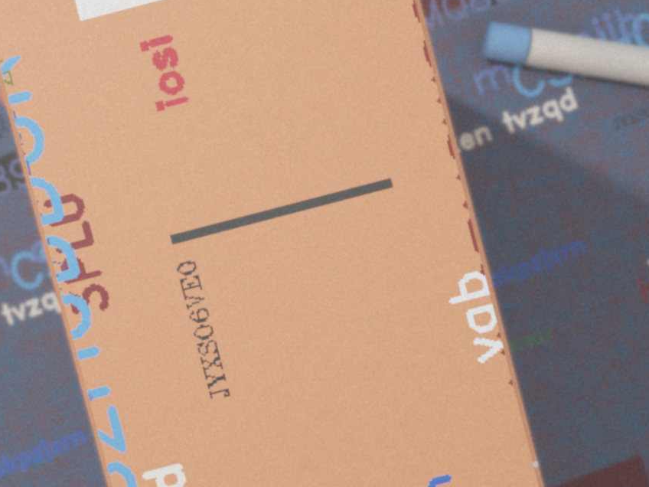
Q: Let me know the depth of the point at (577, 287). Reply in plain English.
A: The point at (577, 287) sits 37cm from the camera.
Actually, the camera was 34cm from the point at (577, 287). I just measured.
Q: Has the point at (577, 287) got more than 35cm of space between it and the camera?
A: No
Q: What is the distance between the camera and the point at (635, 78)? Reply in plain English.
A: The distance from the camera to the point at (635, 78) is 33cm.
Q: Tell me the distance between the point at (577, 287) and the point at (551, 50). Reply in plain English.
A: The direct distance between the point at (577, 287) and the point at (551, 50) works out to 7cm.
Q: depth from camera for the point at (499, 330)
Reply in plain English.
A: The camera sees the point at (499, 330) at a depth of 14cm.
